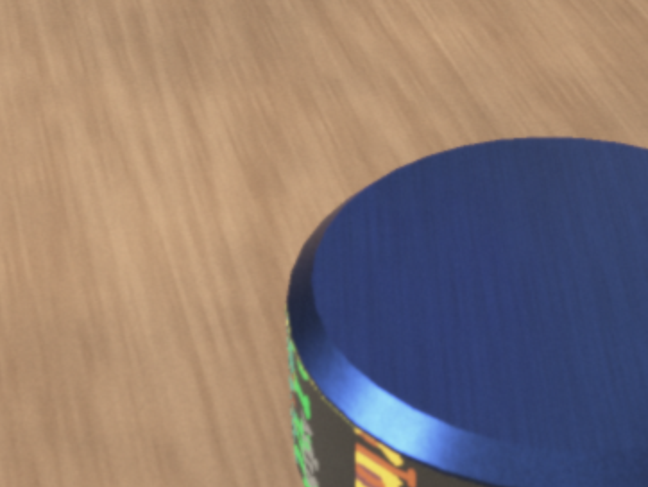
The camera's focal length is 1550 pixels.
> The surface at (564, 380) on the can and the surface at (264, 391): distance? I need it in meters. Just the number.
0.069
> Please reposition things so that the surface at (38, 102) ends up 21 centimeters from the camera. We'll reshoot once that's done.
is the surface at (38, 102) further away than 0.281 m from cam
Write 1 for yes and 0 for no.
1
